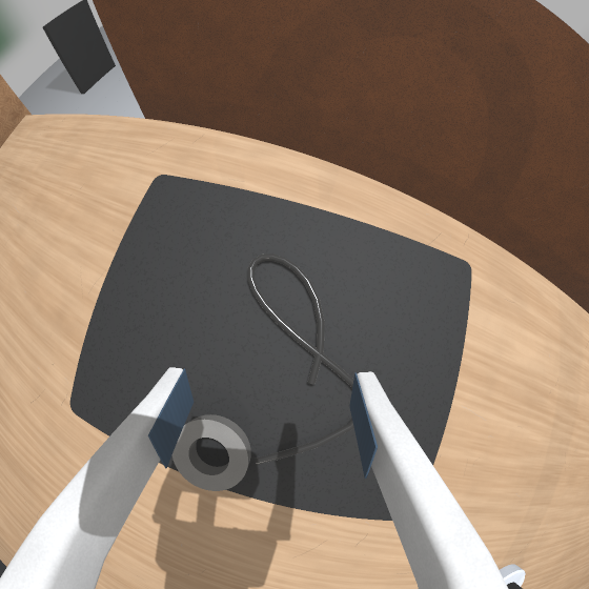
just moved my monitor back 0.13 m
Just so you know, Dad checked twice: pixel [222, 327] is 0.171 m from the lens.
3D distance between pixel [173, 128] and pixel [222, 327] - 0.199 m
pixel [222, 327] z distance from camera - 0.171 m
